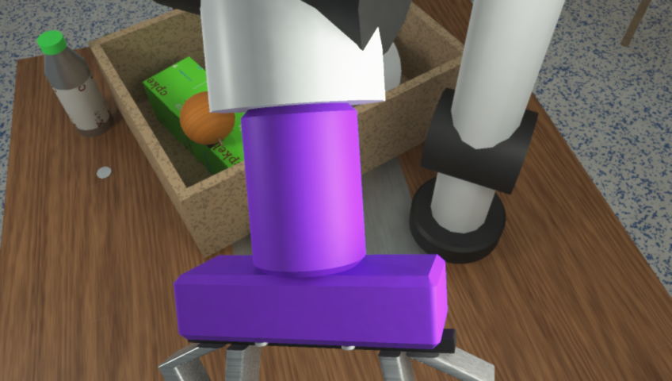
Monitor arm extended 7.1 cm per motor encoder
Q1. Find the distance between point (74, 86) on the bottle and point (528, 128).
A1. Going straight from point (74, 86) on the bottle to point (528, 128) covers 55.5 cm.

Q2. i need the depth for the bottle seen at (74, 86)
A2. The depth of the bottle seen at (74, 86) is 72.3 cm.

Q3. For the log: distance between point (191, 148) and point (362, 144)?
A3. Measured point to point, point (191, 148) and point (362, 144) are 23.2 cm apart.

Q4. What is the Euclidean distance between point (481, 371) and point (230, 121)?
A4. From point (481, 371) to point (230, 121) it is 50.6 cm.

